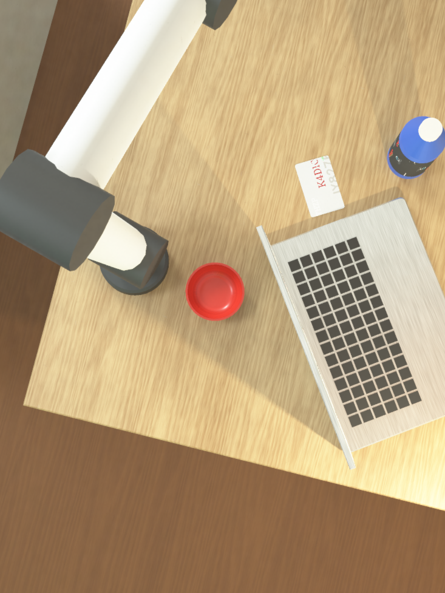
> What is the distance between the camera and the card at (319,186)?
140.8cm
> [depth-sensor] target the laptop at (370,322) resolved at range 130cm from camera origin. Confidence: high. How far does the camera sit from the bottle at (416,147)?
122.1cm
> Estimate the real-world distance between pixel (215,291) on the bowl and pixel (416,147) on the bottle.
34.2cm
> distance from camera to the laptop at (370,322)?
130cm
